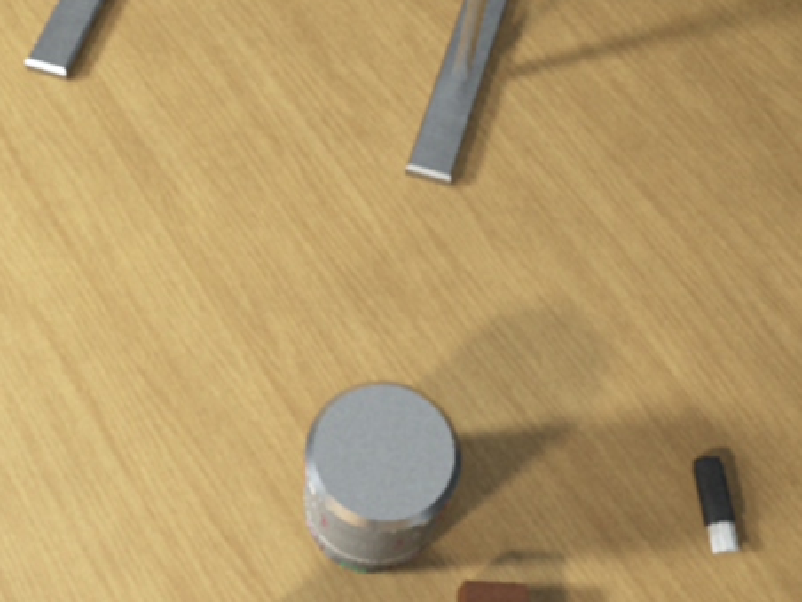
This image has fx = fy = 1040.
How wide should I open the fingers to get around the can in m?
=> approximately 0.071 meters
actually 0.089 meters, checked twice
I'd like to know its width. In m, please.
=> 0.089 meters
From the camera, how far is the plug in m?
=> approximately 0.713 meters
